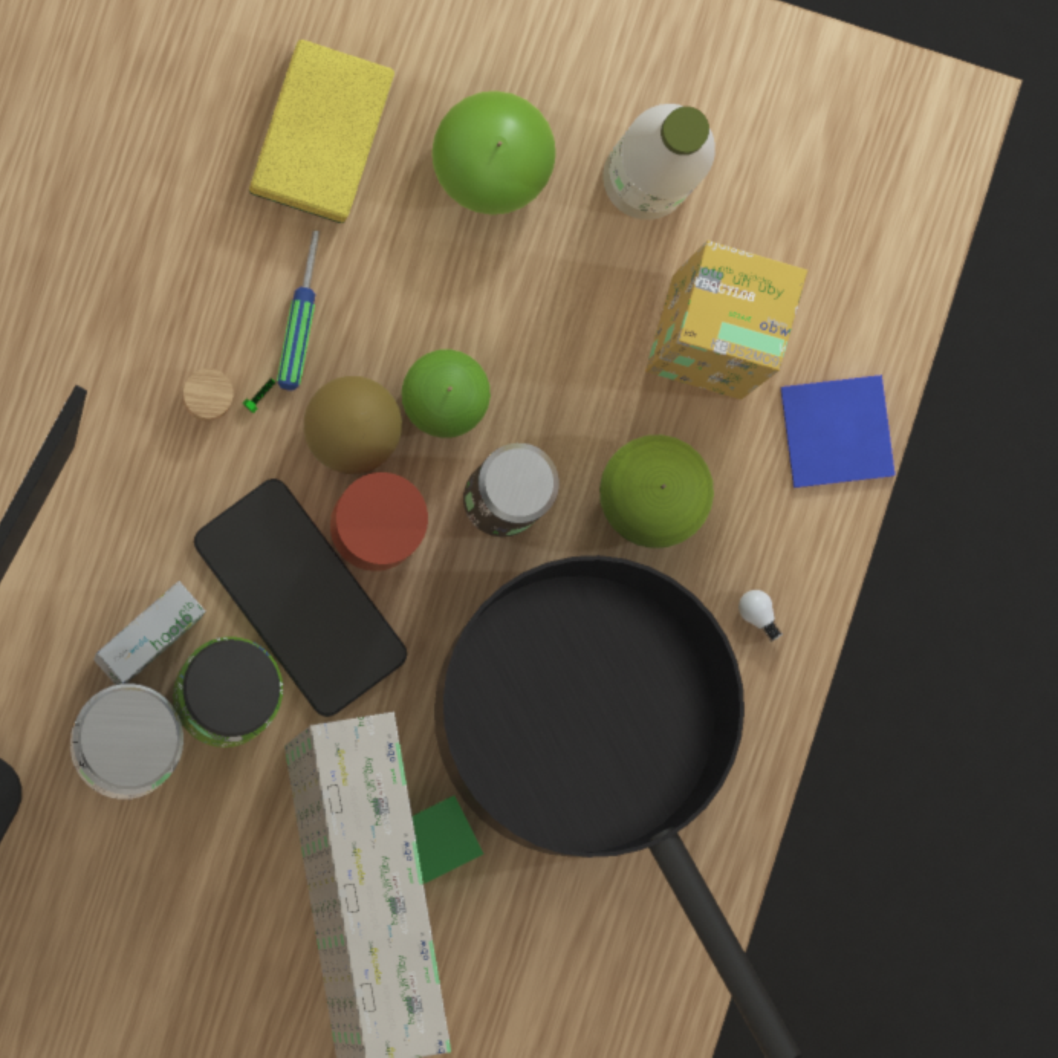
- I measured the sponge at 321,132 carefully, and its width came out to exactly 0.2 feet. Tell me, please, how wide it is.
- 0.2 feet
